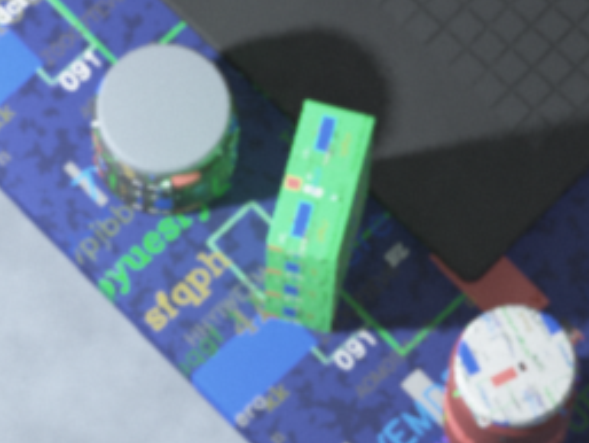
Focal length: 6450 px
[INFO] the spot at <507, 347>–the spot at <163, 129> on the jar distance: 0.8 ft
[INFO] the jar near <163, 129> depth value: 12.6 ft
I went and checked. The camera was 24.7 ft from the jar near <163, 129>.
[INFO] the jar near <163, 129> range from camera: 24.7 ft
